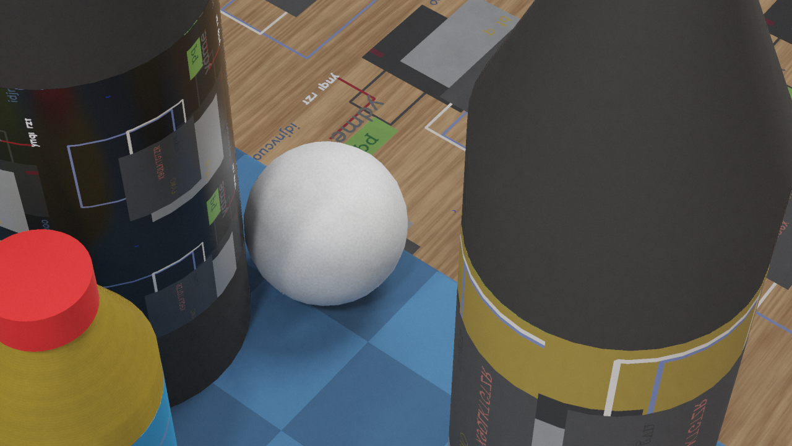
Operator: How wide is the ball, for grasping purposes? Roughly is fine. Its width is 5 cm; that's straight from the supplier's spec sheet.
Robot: 5 cm
